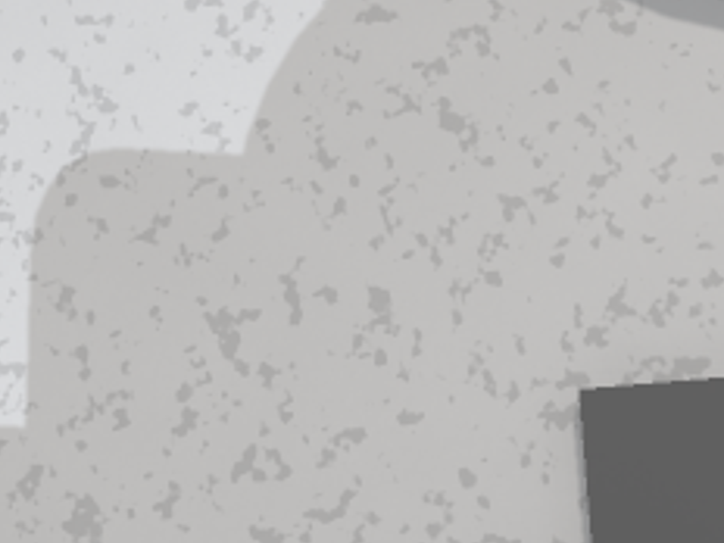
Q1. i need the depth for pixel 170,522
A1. 156 mm

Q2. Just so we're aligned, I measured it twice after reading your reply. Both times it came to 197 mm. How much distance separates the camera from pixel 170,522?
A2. 197 mm

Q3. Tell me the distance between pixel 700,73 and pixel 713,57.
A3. 3 mm

